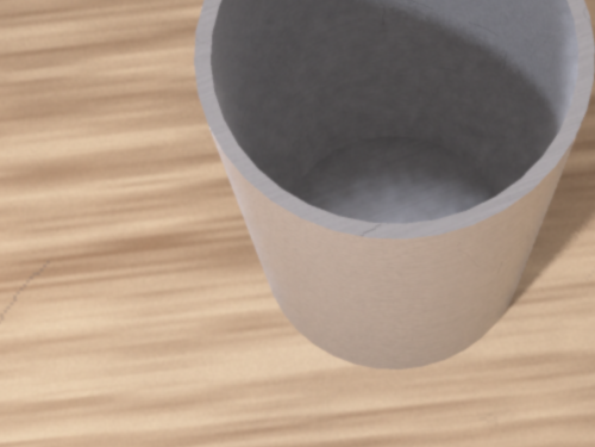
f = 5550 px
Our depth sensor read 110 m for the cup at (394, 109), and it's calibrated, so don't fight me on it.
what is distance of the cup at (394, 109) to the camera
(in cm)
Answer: That 110 m doesn't fit this picture. I'd estimate 108.7cm.
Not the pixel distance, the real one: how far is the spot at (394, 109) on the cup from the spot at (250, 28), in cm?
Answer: About 6.2cm
